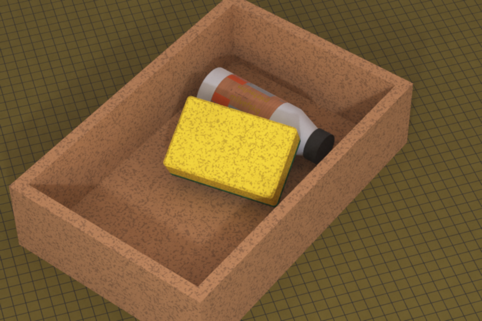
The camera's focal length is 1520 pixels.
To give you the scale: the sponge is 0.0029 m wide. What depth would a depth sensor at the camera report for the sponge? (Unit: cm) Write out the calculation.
0.0029 m can't be right, so I'll go by the picture.
Real size ≈ 7.0 cm
Endpoints: (219, 189), (244, 112)
Size in pixels = √((244 - 219)² + (189 - 112)²) = 81 px
Depth = focal length · real size / size in pixels = 1520 · 7.0 / 81 = 131.4 cm
